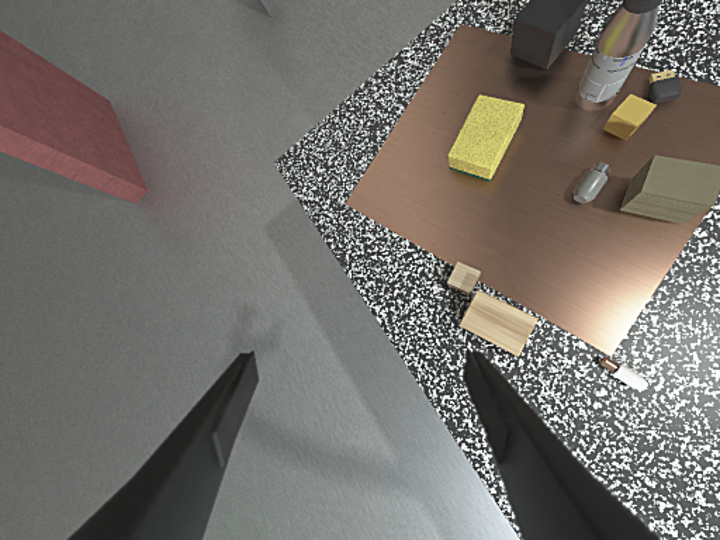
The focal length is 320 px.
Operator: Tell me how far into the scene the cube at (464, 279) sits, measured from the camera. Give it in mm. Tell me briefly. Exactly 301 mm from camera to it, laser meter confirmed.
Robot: That's 301 mm.
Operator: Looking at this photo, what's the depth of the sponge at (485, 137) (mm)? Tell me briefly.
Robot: The depth is 313 mm.
